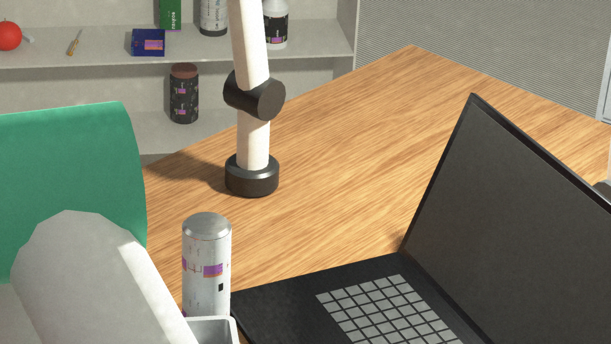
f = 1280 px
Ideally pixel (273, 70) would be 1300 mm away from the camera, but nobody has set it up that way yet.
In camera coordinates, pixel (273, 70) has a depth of 3003 mm.
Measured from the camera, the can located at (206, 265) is 1357 mm away.
